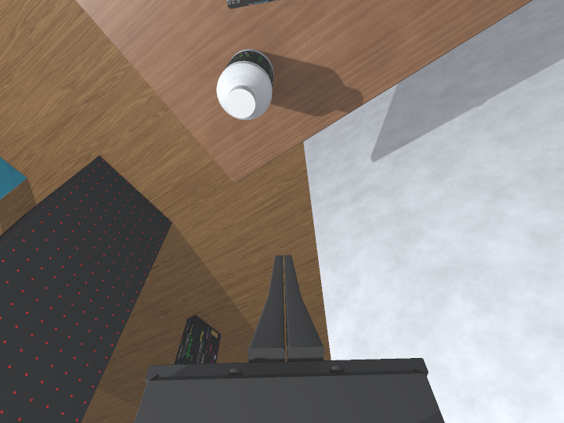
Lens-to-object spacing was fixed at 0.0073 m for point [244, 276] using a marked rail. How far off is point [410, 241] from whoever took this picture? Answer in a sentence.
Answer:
Point [410, 241] sits about 0.645 m away.
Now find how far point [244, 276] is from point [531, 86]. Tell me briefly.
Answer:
Estimated: 1.624 m.
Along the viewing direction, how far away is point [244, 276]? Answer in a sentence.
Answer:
0.0073 m can't be right. It looks like about 1.986 m.
